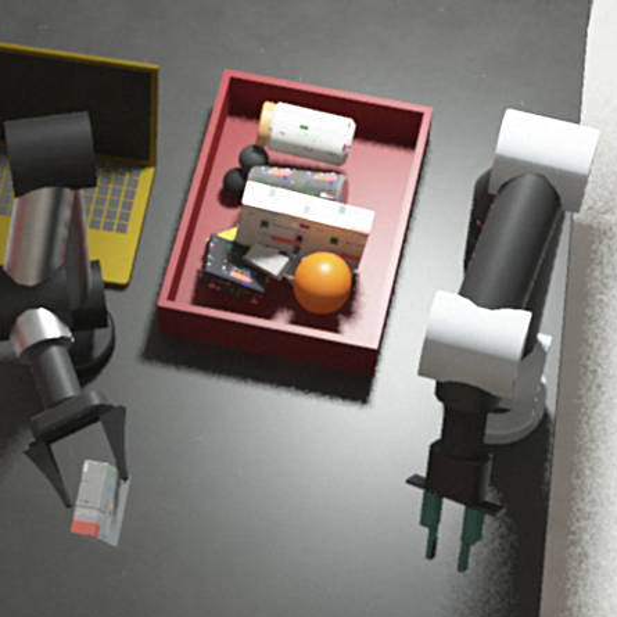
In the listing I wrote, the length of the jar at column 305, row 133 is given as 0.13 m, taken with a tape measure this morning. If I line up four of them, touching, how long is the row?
0.52 m
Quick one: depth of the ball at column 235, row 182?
About 3.53 m
